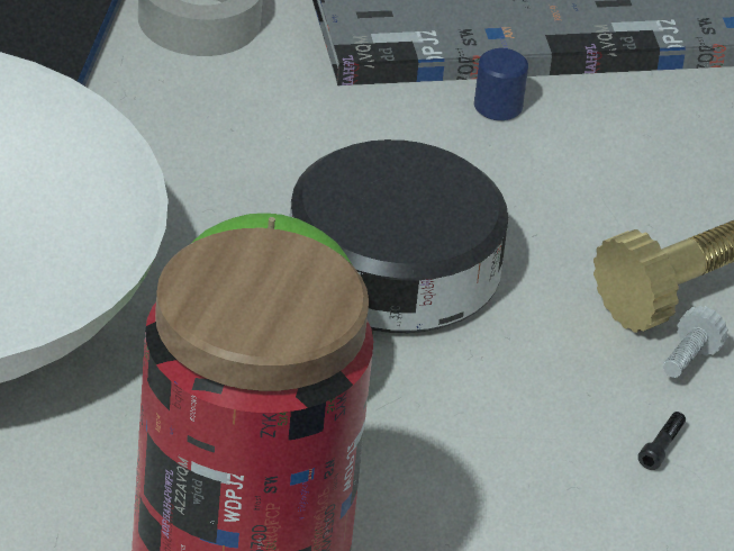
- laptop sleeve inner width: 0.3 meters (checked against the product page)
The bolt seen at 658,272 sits 1.5 meters from the camera.
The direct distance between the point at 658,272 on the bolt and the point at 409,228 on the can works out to 0.1 meters.
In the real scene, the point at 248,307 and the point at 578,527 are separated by 0.2 meters, point to point.
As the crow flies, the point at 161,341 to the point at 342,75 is 0.4 meters.
